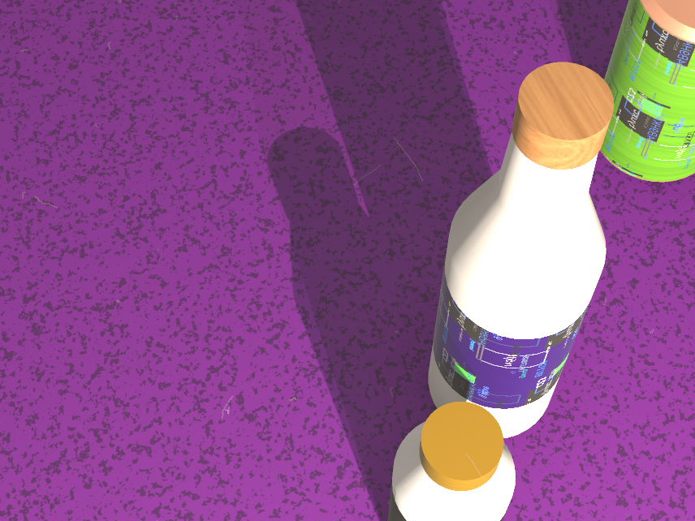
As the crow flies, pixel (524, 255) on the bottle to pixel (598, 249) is 3.6 centimeters.
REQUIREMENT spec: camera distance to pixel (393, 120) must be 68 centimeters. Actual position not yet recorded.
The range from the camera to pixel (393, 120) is 65 centimeters.
